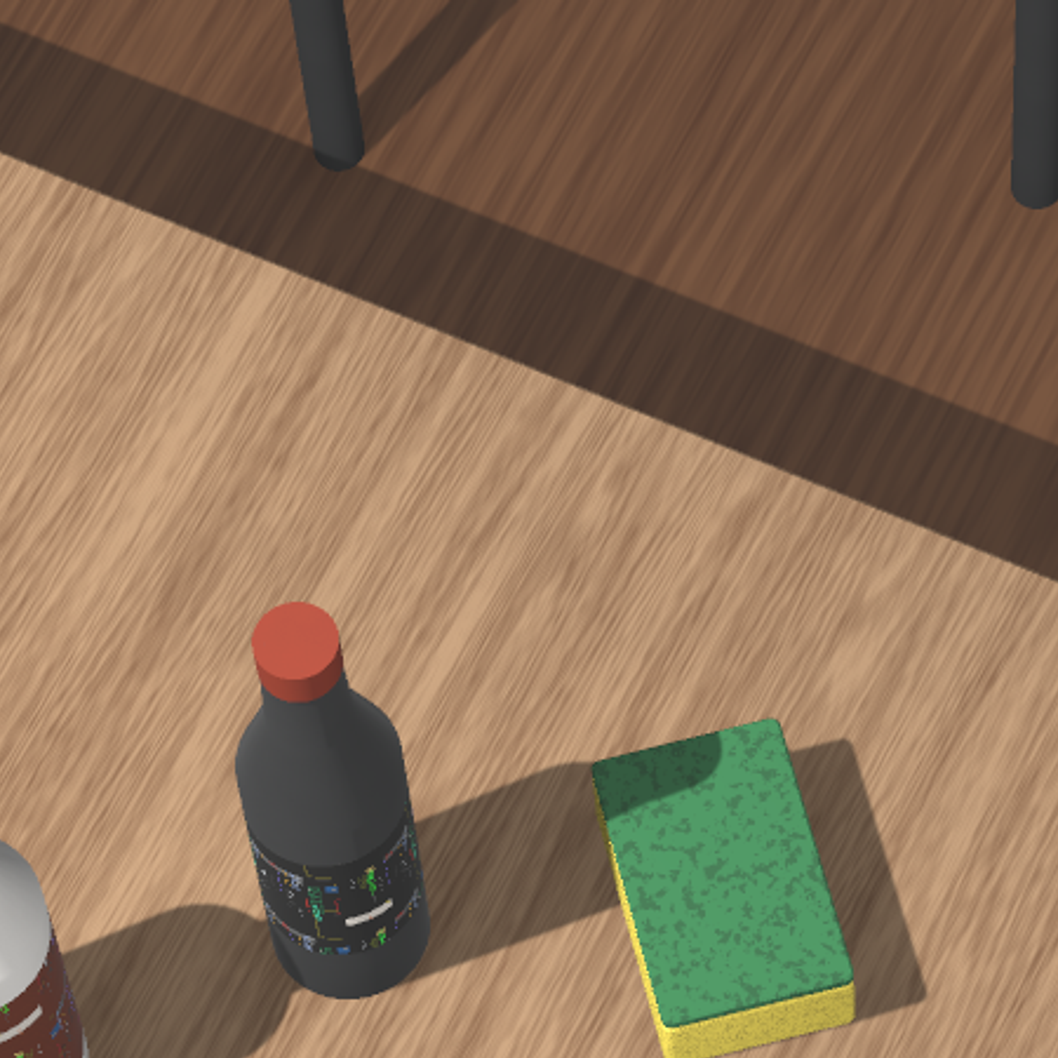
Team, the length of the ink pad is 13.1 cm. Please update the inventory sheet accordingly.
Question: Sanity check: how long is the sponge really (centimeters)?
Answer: 12

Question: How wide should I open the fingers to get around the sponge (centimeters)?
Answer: 8

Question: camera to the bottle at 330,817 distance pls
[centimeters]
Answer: 222

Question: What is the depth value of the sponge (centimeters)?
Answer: 231

